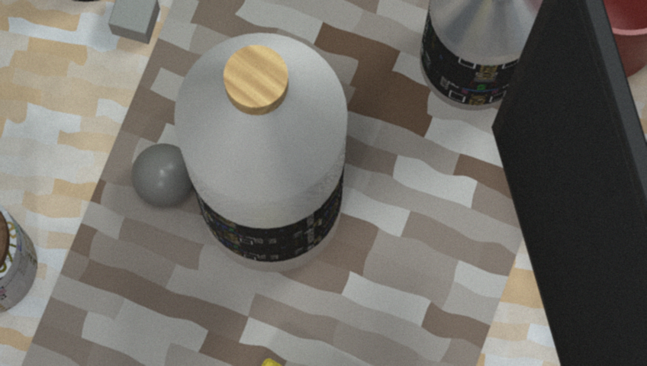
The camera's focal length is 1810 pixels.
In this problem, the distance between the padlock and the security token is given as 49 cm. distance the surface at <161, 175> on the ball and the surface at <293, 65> 24.7 cm
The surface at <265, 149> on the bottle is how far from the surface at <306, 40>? I get 29.9 cm.
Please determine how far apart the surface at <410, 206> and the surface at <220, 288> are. About 13.1 cm, straight-line.
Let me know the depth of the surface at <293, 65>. The camera is 88.5 cm from the surface at <293, 65>.
